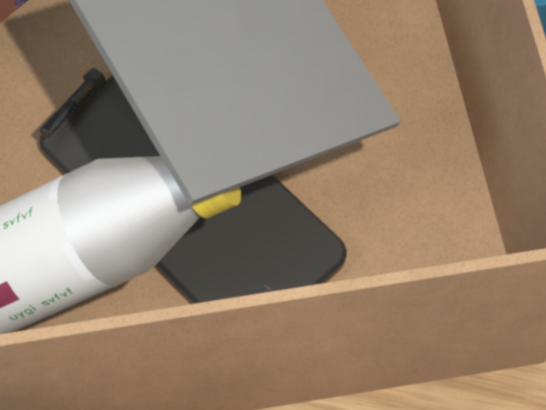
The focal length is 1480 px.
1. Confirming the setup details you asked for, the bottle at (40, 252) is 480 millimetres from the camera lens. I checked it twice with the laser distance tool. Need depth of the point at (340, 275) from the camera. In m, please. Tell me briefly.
The depth is 0.55 m.
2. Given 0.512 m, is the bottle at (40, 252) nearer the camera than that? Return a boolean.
True
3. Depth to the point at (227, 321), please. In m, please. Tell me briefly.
It's 0.445 m away.
